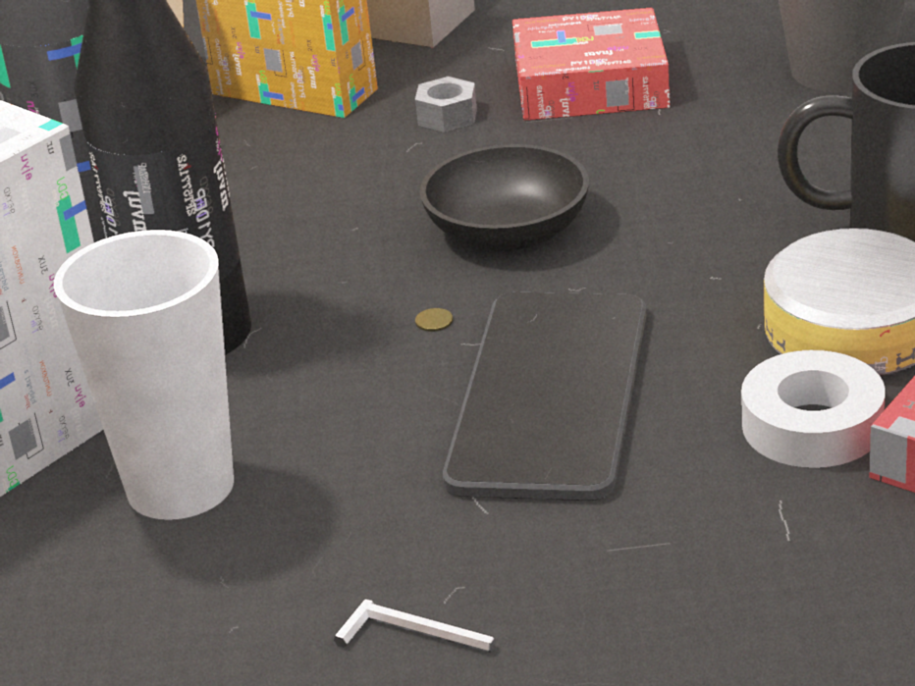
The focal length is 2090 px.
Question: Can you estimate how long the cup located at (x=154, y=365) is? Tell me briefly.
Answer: Around 4.8 in long.

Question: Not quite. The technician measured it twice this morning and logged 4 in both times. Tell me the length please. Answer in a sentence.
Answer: It's 4 in.

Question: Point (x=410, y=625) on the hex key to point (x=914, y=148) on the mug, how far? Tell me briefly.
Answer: 11.4 in

